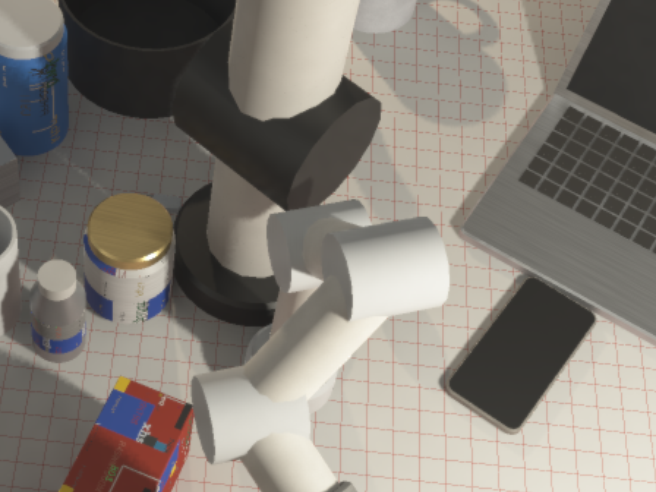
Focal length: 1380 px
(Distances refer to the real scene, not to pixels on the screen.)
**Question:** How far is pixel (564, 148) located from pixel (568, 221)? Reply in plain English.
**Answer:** Close to 85 mm.

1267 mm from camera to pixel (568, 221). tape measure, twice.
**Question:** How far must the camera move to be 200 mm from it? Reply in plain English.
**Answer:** That would be 1067 mm.

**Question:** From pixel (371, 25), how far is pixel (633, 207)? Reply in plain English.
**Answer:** It comes to 310 mm.

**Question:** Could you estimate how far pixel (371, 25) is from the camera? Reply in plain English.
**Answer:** That's 1376 mm.

